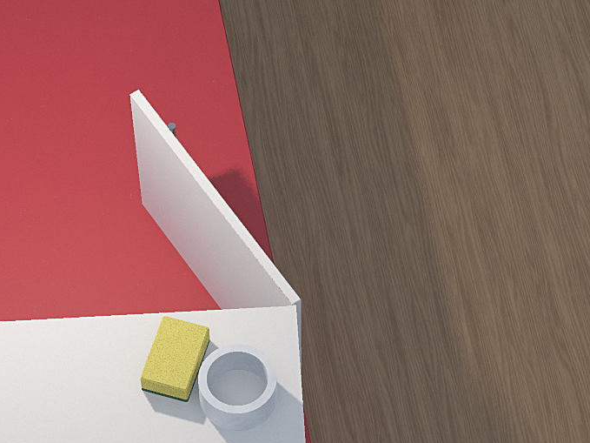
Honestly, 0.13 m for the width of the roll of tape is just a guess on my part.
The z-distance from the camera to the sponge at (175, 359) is 3.05 m.
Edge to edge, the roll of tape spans 0.1 m.
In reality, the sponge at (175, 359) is 0.06 m wide.
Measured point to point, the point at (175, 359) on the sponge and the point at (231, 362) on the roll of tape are 0.07 m apart.
